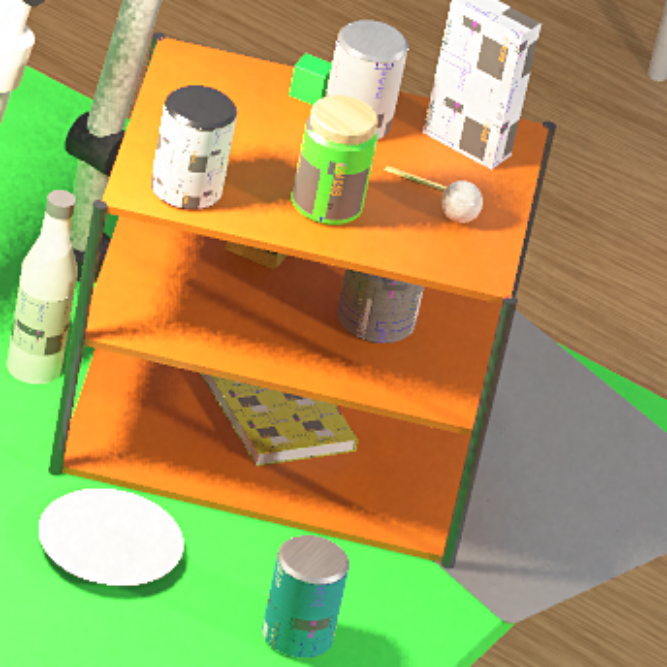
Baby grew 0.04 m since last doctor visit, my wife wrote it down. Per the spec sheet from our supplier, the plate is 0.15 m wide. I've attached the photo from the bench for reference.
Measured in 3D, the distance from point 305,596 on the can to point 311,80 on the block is 0.56 m.
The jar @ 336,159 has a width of 0.07 m.
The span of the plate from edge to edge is 0.15 m.
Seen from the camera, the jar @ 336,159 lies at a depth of 4.9 m.
